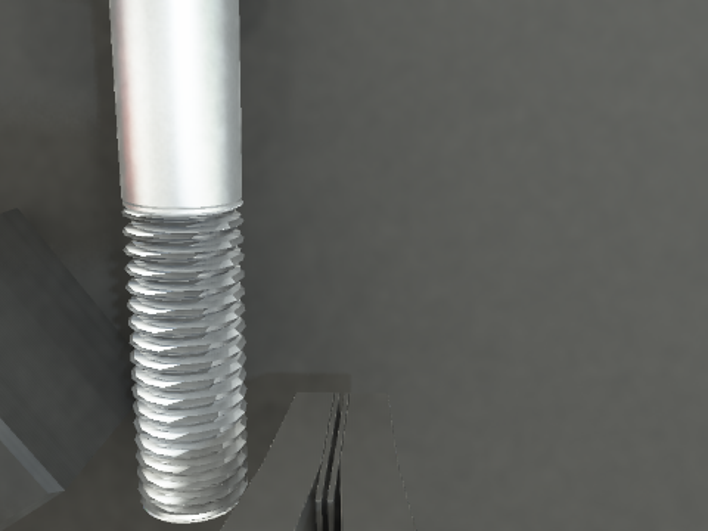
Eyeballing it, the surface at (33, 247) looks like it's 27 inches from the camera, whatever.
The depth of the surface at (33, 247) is 5.5 inches.
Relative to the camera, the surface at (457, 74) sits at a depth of 5.1 inches.
